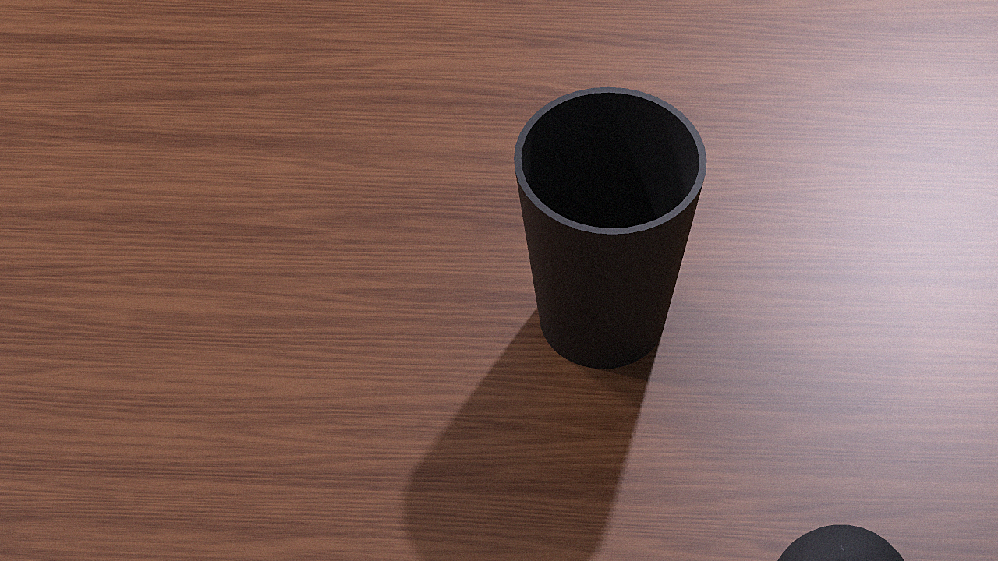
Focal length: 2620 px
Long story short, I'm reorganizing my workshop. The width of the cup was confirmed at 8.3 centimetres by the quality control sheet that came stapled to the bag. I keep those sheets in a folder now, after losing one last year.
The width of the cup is 8.3 centimetres.
